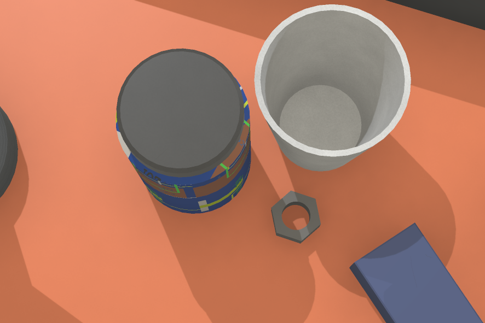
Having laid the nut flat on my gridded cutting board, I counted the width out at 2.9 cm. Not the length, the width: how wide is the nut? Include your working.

True size ≈ 2.9 cm, as given
There's nothing to calculate: the width is 2.9 cm.
